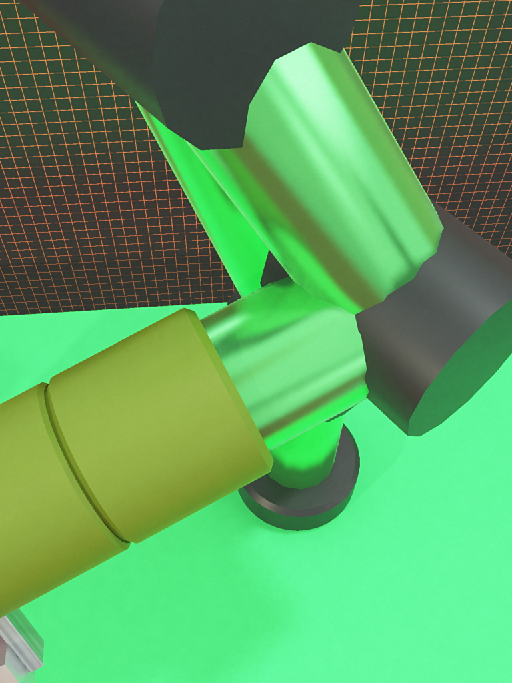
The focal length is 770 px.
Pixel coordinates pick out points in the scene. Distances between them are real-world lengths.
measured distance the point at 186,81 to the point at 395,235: 8.8 centimetres
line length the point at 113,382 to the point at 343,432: 34.8 centimetres
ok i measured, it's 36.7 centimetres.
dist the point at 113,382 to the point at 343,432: 36.7 centimetres
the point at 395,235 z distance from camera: 25.5 centimetres
